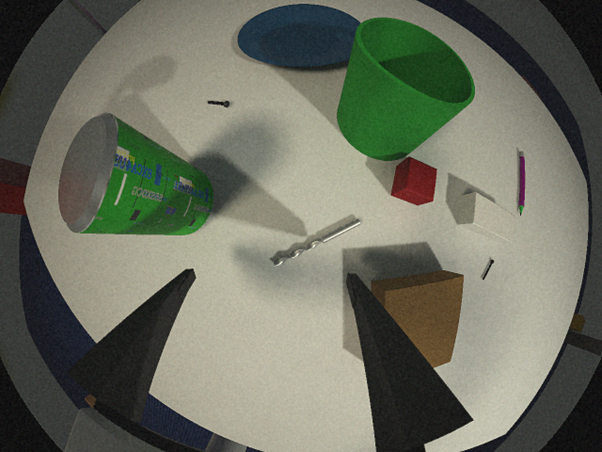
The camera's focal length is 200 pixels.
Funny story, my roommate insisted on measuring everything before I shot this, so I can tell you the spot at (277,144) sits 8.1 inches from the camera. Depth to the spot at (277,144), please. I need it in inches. 8.1 inches.
